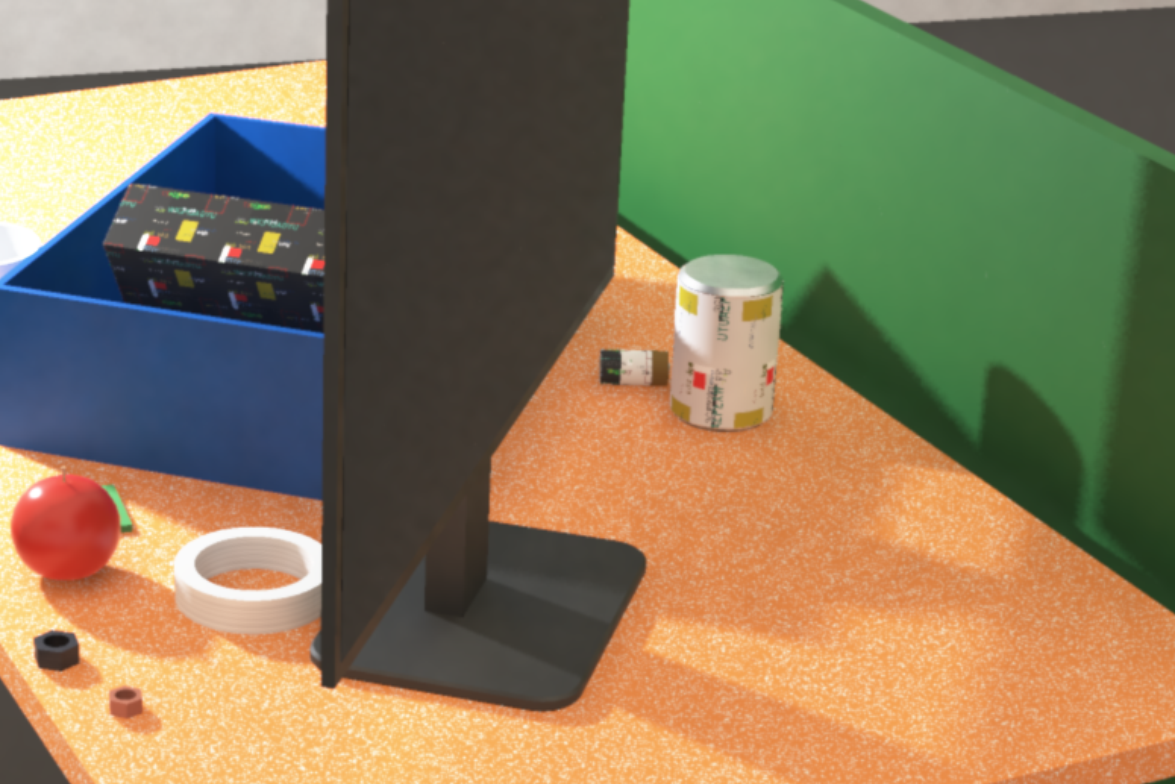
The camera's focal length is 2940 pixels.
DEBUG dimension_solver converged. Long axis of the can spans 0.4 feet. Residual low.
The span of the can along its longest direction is 0.4 feet.
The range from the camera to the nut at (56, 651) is 5.7 feet.
